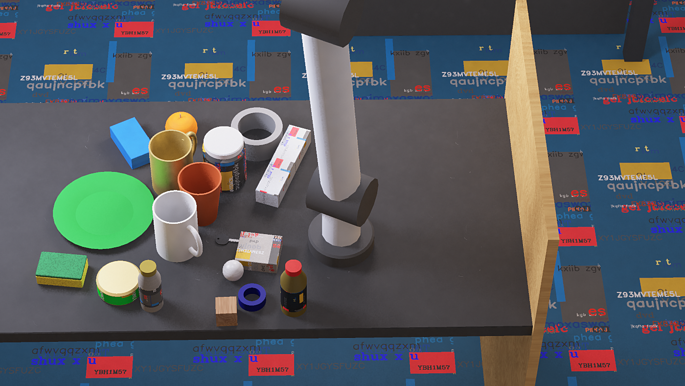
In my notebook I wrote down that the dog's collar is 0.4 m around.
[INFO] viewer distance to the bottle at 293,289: 3.2 m
